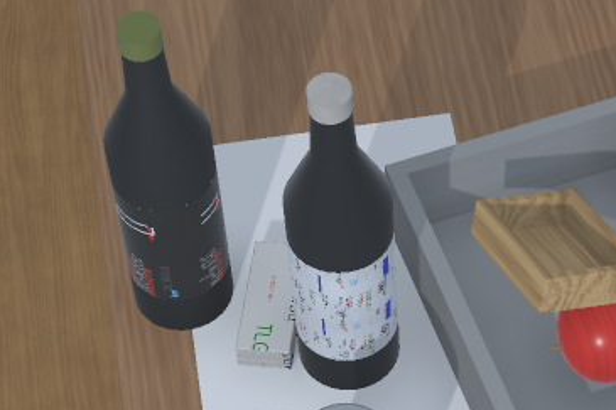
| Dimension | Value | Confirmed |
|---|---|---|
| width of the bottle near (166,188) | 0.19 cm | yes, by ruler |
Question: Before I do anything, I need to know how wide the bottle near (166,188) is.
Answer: Roughly 7 cm. The 0.19 cm figure must have the wrong number or unit.

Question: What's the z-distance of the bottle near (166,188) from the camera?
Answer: Roughly 167 cm from the viewpoint.

